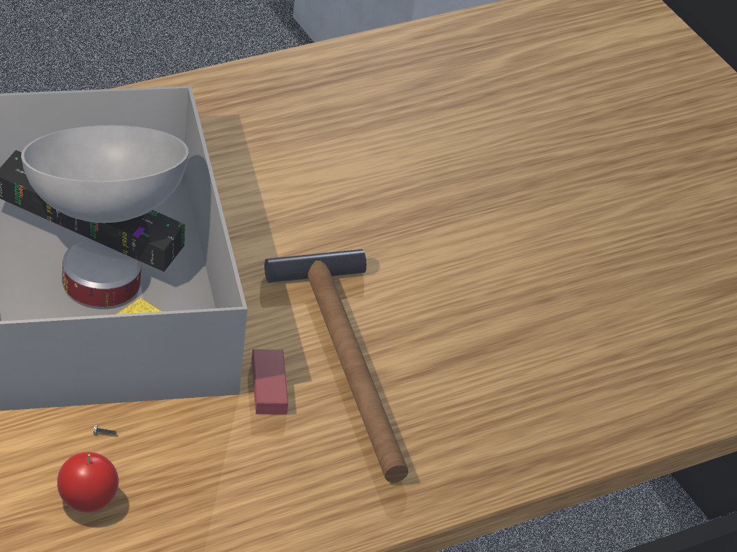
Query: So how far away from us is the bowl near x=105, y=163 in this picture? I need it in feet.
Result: 8.3 feet
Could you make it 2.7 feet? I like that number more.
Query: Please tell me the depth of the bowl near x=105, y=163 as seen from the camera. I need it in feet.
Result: 8.3 feet
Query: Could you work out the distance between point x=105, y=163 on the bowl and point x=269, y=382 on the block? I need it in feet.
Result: 1.1 feet
